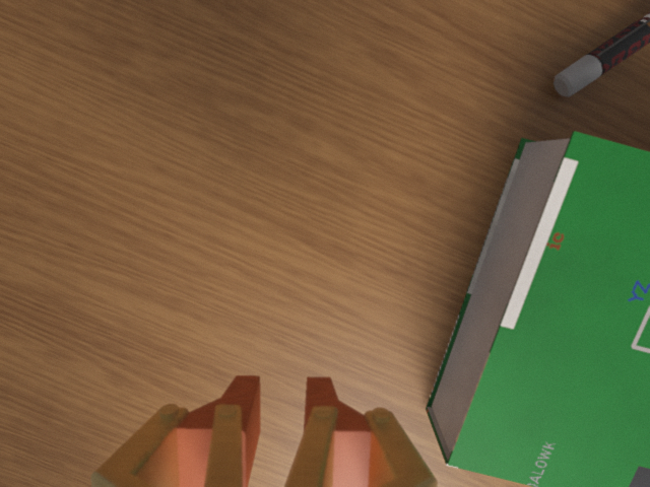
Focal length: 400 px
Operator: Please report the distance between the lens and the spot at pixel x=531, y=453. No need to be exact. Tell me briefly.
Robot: The distance between the lens and the spot at pixel x=531, y=453 is 0.15 metres.
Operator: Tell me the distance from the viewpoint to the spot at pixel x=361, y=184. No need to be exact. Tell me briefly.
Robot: The distance between the lens and the spot at pixel x=361, y=184 is 0.16 metres.
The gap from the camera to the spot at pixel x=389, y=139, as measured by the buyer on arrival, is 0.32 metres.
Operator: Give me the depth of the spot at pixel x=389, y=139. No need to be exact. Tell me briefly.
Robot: The z-distance from the camera to the spot at pixel x=389, y=139 is 0.32 metres.
